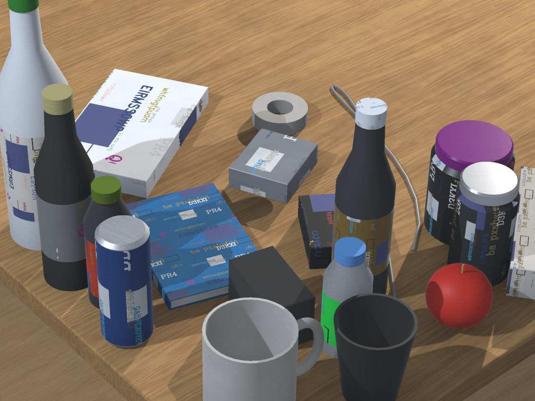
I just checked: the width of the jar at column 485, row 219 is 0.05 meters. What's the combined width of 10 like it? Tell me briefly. That would be 0.5 meters.
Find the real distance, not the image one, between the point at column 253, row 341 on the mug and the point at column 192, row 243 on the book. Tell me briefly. It comes to 0.16 meters.
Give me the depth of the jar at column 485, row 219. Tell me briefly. 1.18 meters from the camera.
